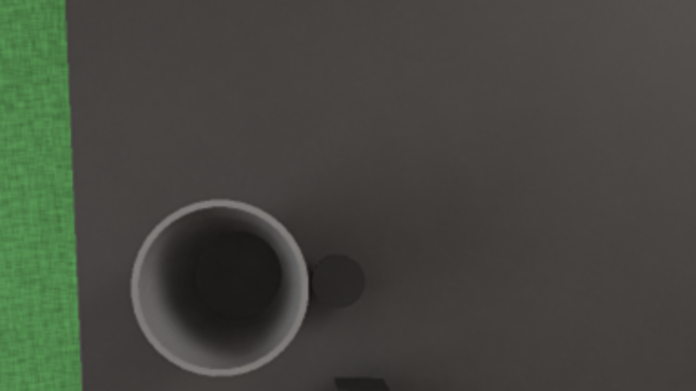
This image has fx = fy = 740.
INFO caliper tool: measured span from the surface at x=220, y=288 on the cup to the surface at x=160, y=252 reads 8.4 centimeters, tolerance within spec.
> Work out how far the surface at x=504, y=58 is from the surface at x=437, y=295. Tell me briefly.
Straight line: 14.7 centimeters.
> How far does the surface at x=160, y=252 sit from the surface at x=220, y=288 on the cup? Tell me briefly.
Based on your figure, 8.4 centimeters.
